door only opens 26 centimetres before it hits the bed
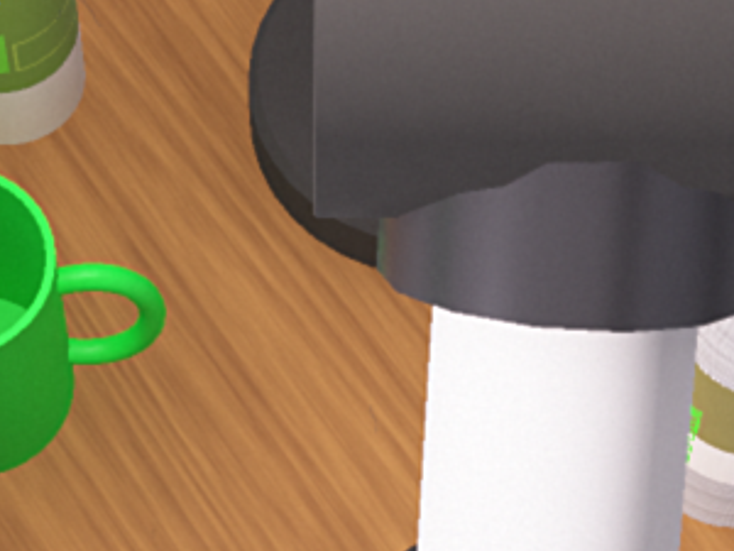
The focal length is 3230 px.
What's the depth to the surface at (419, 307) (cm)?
123.2
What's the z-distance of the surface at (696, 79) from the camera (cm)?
64.2
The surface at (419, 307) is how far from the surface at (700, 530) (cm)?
13.8
